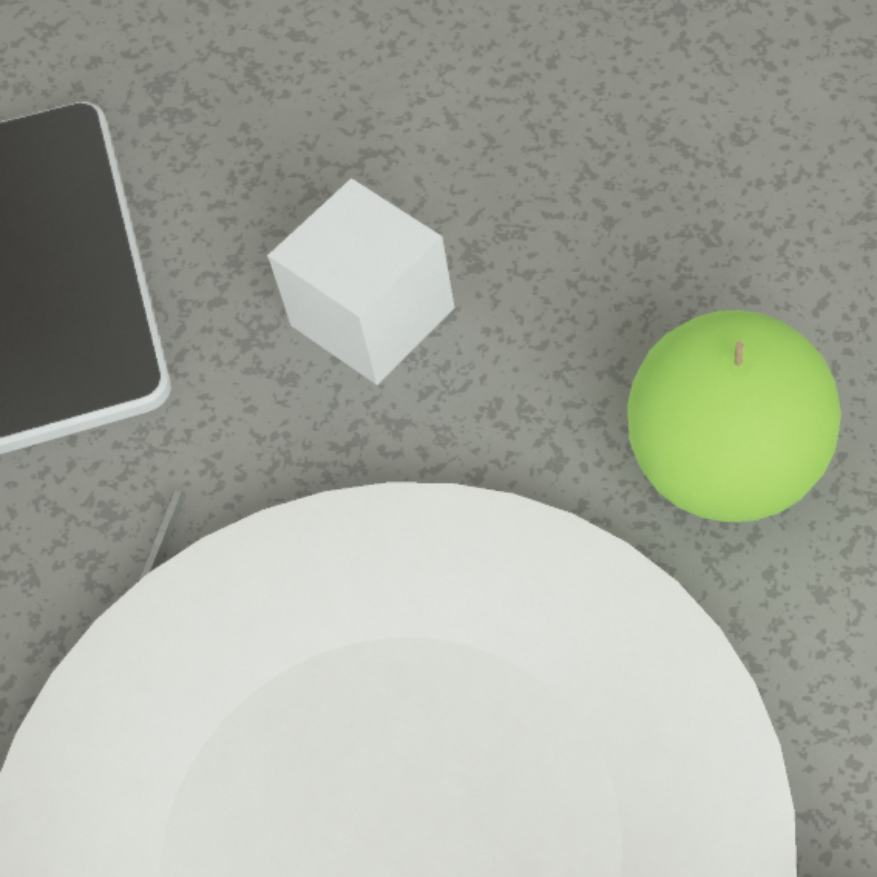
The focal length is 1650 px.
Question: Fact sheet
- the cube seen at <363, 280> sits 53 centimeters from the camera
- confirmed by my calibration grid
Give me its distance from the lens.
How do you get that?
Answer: Depth: about 53.0 cm (your figure)
No estimate is needed, so the answer is 53.0 cm.
